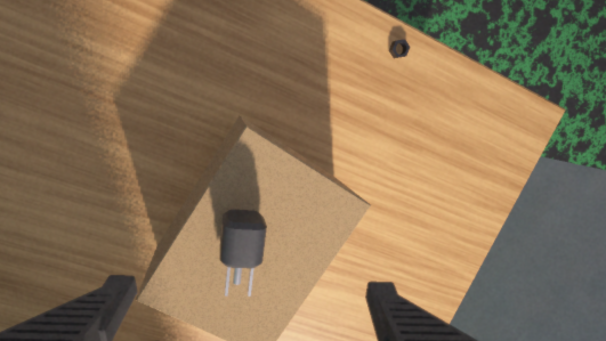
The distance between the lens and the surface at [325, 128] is 289 mm.
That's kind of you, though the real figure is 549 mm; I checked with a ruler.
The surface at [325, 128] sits 549 mm from the camera.
